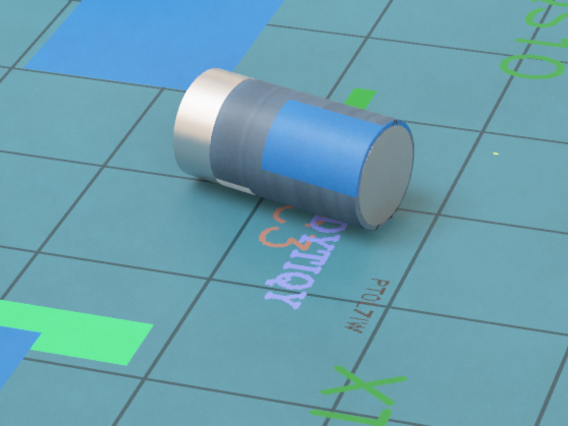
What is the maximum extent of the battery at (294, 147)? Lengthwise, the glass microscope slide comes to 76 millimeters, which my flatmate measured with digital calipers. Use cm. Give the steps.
Distance ~ 63.3 cm
Edge pixels: (178, 111), (408, 182)
Apparent span = sqrt((408 - 178)**2 + (182 - 111)**2) = 241 px
Focal length ~ 2760 px
Physical span = distance * apparent span / focal length = 63.3 * 241 / 2760 = 5.5 cm
